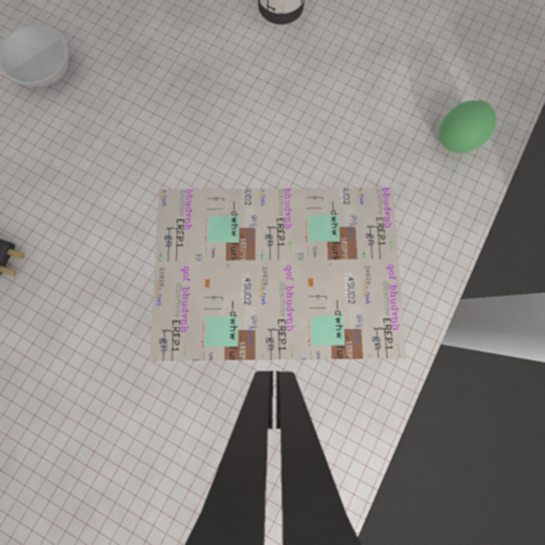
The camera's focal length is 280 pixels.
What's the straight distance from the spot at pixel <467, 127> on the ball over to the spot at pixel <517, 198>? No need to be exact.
approximately 94 cm
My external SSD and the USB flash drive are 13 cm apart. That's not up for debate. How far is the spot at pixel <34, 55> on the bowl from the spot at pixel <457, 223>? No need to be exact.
approximately 60 cm
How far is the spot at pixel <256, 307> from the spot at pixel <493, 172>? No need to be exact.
approximately 35 cm
